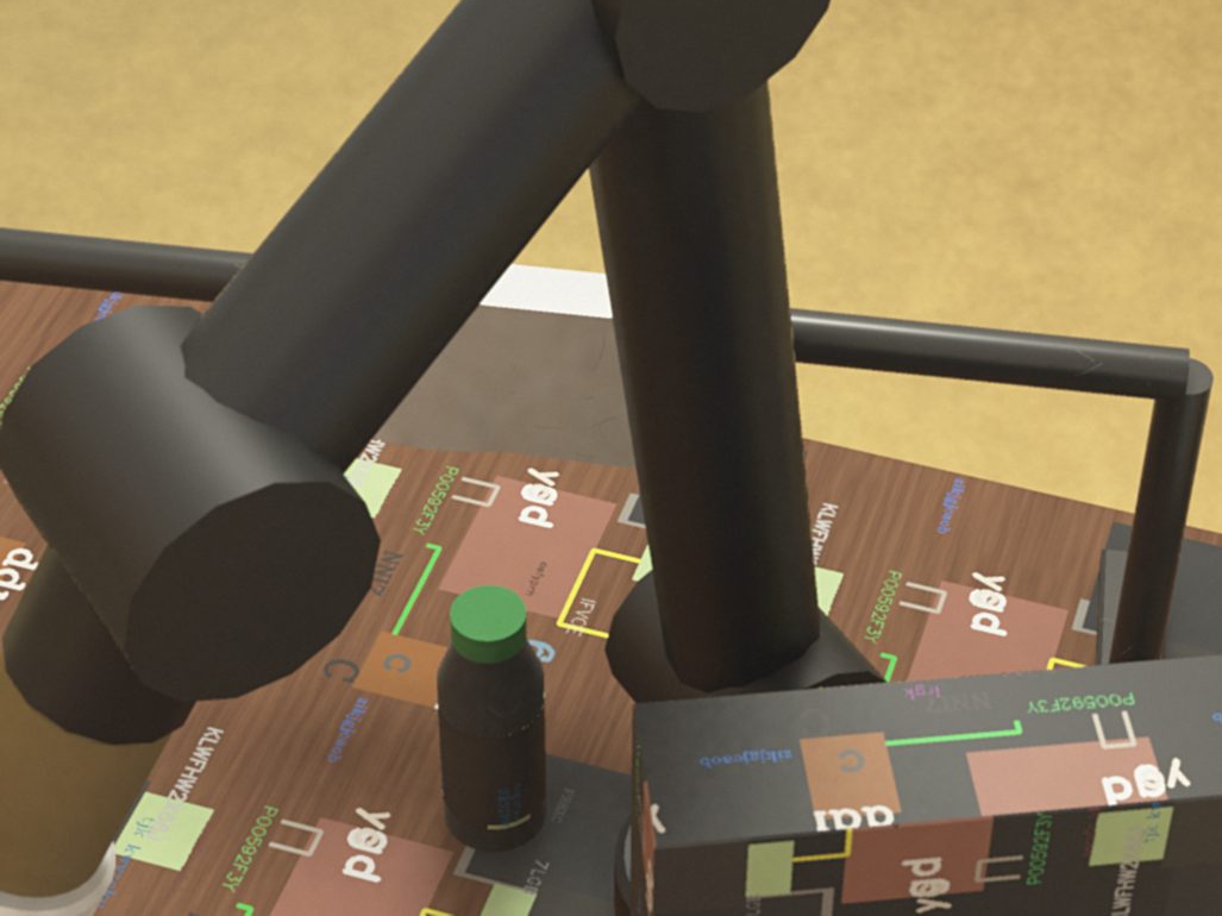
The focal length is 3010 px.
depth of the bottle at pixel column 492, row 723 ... 1.2 m.
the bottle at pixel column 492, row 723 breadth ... 0.04 m.
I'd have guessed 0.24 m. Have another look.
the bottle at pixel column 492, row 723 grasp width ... 0.04 m.
